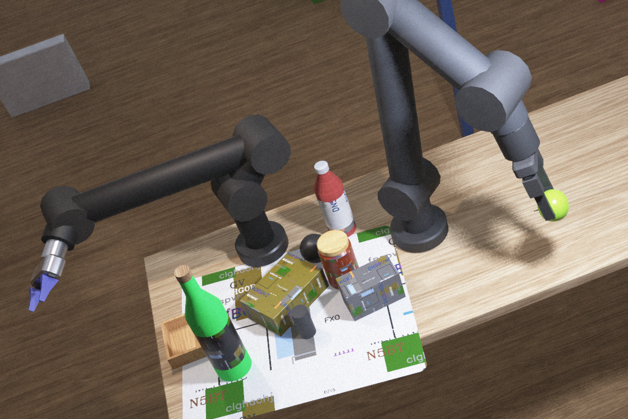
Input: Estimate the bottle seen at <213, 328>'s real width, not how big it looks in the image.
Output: Probably around 0.07 m.
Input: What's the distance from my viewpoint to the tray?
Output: Looks like 1.9 m.
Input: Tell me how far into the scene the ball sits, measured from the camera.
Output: Roughly 1.93 m from the viewpoint.
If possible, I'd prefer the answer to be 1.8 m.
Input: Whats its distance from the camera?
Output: 1.93 m.
